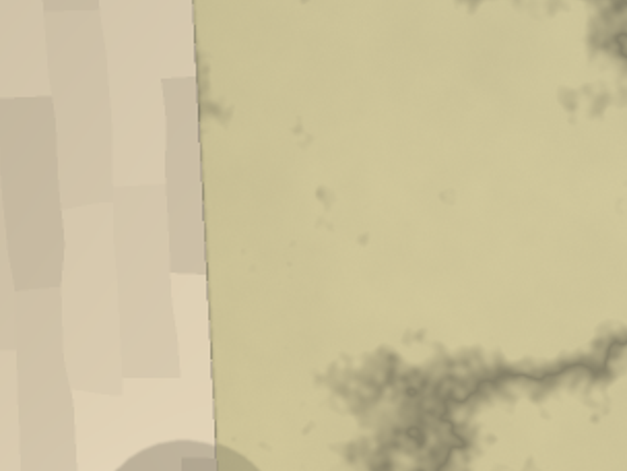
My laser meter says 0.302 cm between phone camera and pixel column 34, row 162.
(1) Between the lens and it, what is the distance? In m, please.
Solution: About 0.302 metres, going by the photo. Is 0.302 cm a typo?
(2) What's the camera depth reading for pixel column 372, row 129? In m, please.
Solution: 0.27 metres
